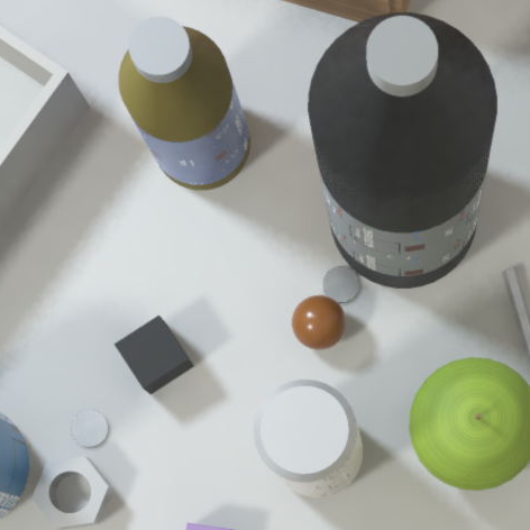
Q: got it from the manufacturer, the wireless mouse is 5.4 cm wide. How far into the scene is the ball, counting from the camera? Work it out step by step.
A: True size ≈ 3.1 cm
Opposite edges: (292, 322), (346, 322)
Size in pixels = 346 - 292 = 54 px
Focal length ≈ 1740 px
Distance from the camera = focal length · true size / size in pixels = 1740 · 3.1 / 54 = 99.9 cm
